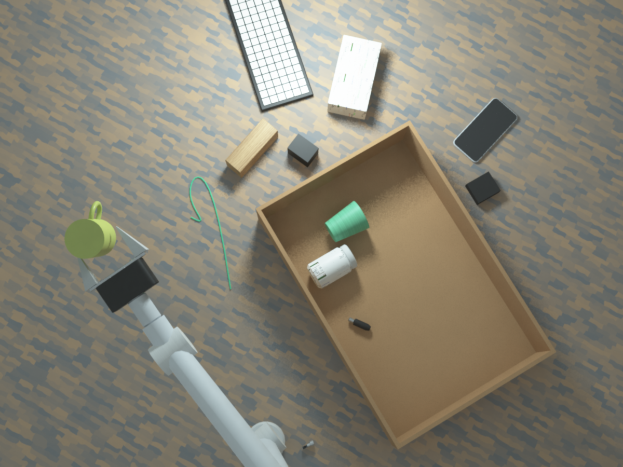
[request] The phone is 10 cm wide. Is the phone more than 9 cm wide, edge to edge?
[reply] yes
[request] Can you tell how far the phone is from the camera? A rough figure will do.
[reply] about 279 cm
